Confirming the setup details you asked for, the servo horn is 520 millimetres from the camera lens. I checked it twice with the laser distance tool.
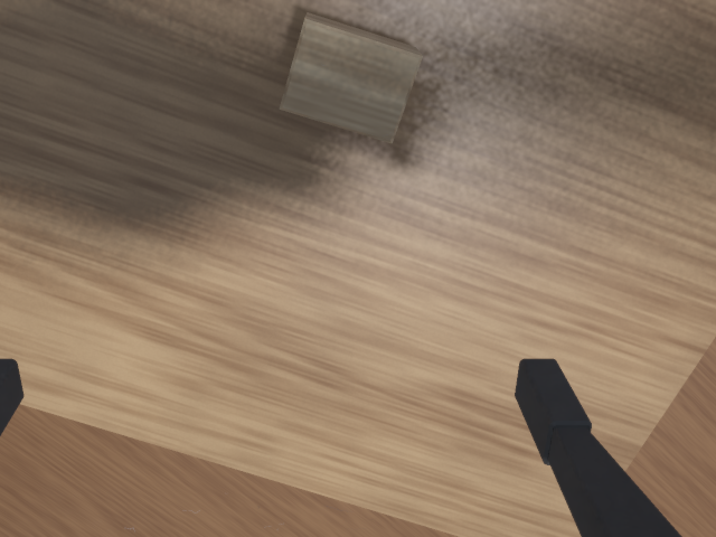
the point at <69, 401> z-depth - 272 millimetres.
